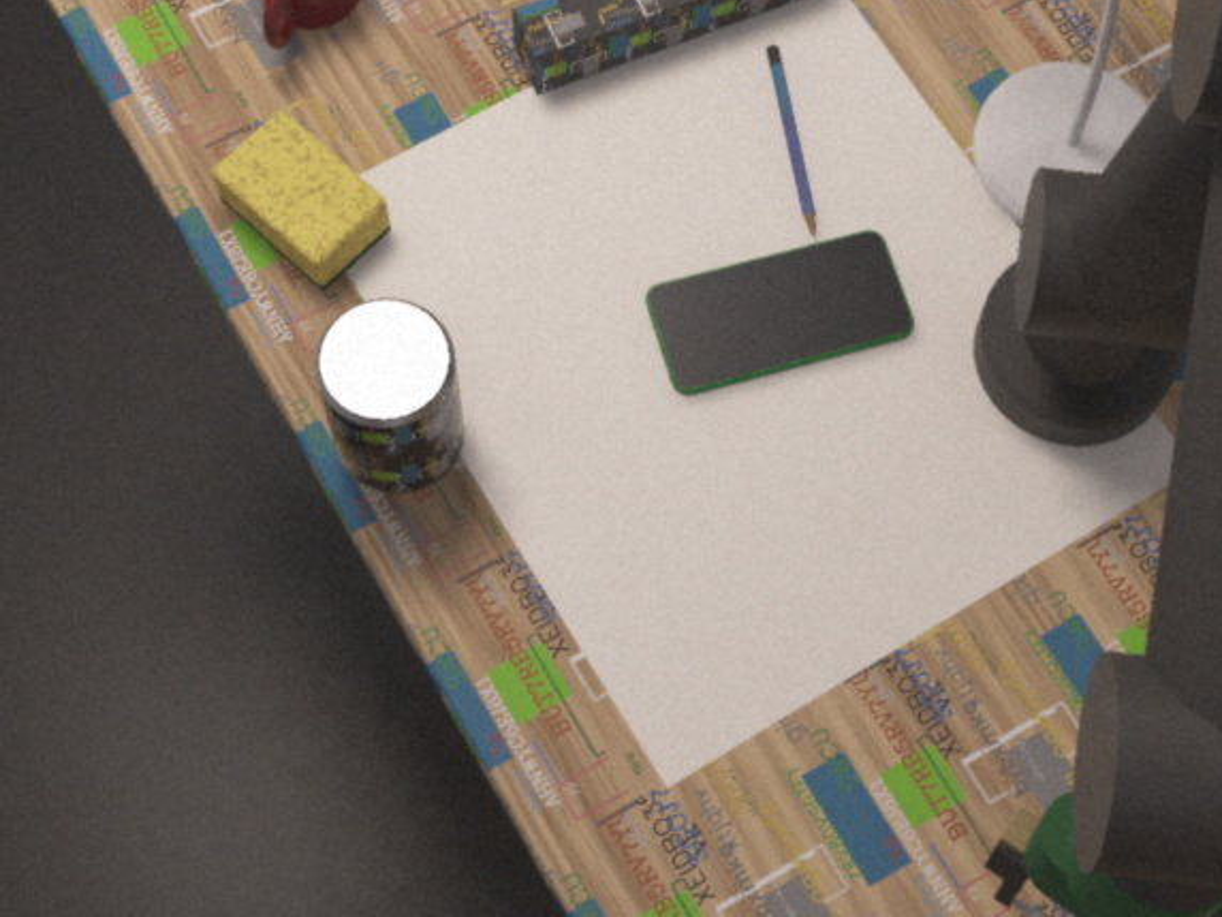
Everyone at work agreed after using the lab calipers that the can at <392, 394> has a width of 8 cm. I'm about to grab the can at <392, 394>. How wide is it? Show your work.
Physical size = 8.0 cm (as stated)
Answer: 8.0 cm
